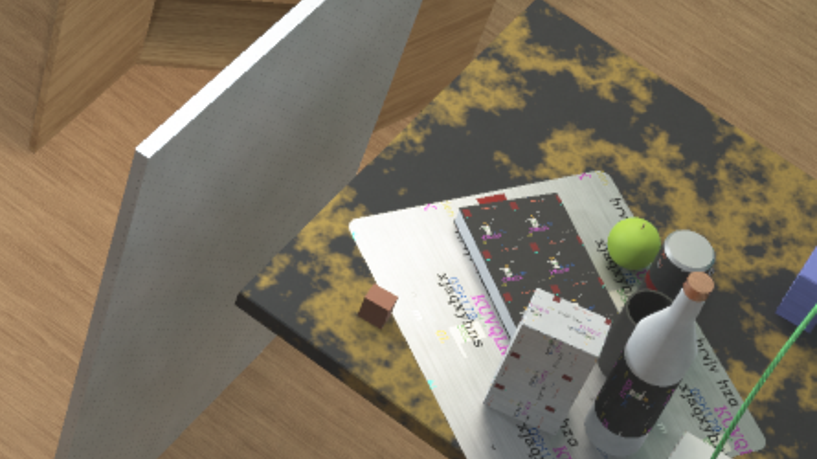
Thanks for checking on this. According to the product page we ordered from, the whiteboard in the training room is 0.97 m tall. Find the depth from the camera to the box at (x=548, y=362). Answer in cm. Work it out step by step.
Actual size ≈ 9.8 cm
Edge pixels: (509, 343), (585, 381)
Size in the image = sqrt((585 - 509)^2 + (381 - 343)^2) = 85 px
Focal length ≈ 2400 px
Distance = focal length * actual size / size in the image = 2400 * 9.8 / 85 = 276.7 cm
